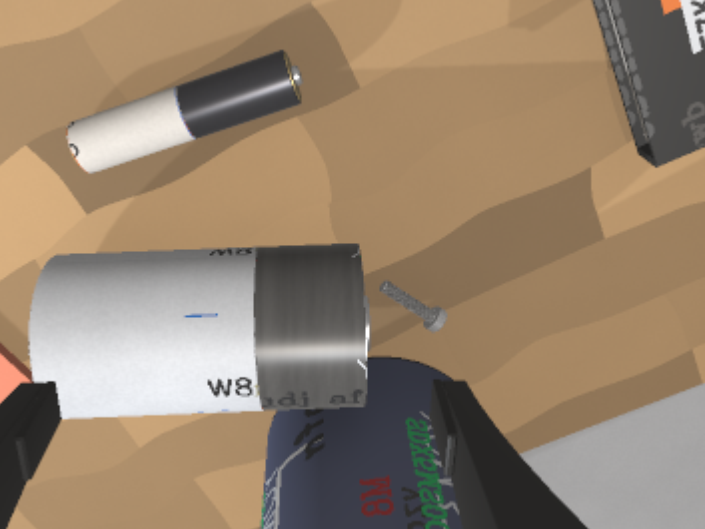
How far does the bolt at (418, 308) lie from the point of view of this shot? 6.2 inches
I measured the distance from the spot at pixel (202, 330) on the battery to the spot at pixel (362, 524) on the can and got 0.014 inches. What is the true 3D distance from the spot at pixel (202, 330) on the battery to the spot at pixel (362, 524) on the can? It looks closer to 1.7 inches, so I'd double-check that 0.014 inches.
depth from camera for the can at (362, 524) 4.7 inches
